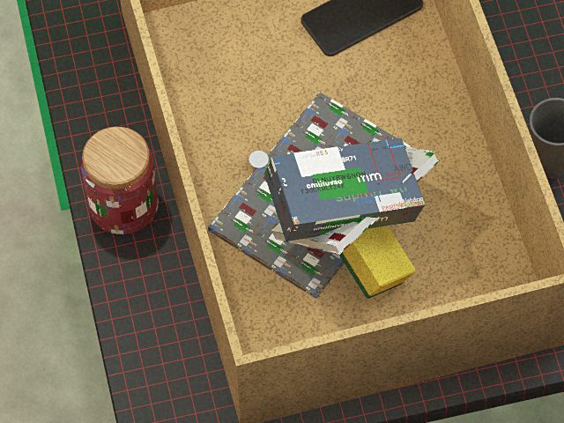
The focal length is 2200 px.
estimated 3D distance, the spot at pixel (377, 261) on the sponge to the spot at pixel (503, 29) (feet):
1.3
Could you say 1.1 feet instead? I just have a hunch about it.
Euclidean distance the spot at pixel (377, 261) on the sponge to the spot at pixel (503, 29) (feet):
1.3
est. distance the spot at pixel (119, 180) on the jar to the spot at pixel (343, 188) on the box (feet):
0.9
